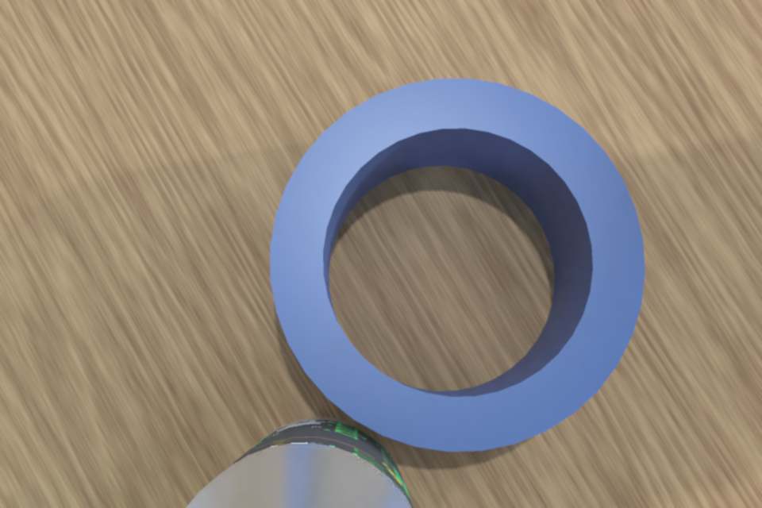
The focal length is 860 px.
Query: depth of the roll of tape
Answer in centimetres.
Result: 26
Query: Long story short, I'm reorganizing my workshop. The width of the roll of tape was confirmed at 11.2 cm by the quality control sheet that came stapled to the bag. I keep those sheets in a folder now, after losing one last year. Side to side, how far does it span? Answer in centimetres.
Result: 11.2
